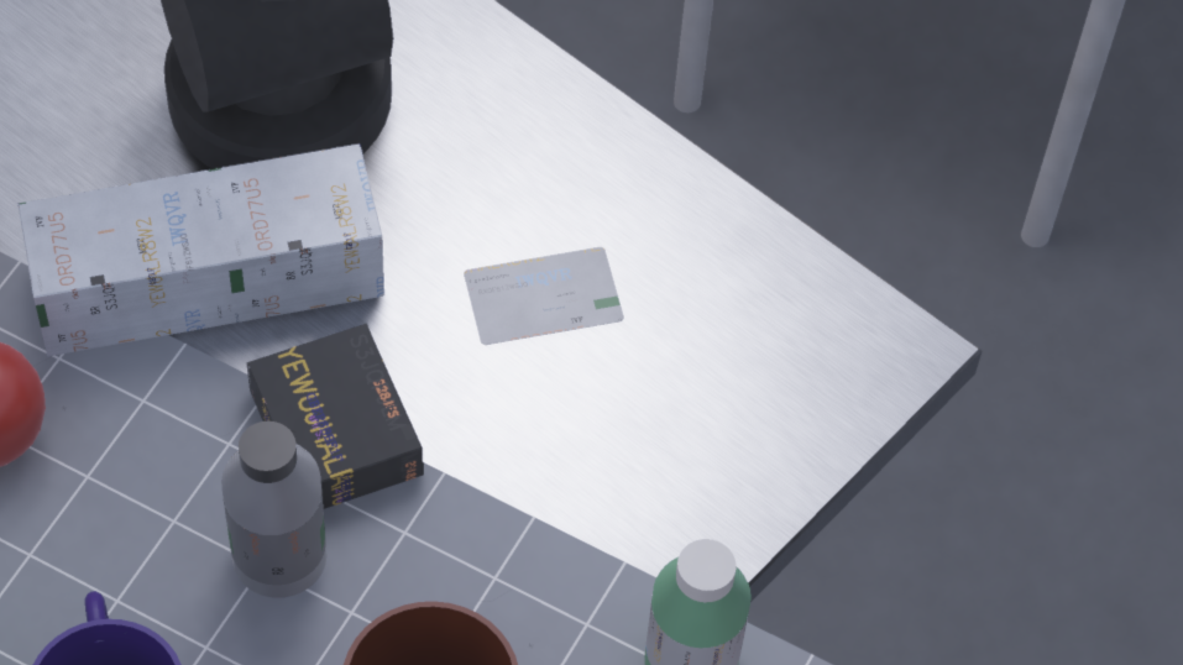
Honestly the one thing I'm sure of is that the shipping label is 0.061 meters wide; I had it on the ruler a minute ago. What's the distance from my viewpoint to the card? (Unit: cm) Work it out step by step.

Actual size ~ 8.5 cm
Opposite edges: (473, 307), (614, 283)
Size in pixels = sqrt((614 - 473)**2 + (307 - 283)**2) = 143 px
Focal length ~ 2820 px
Depth = focal length * actual size / size in pixels = 2820 * 8.5 / 143 = 167.6 cm
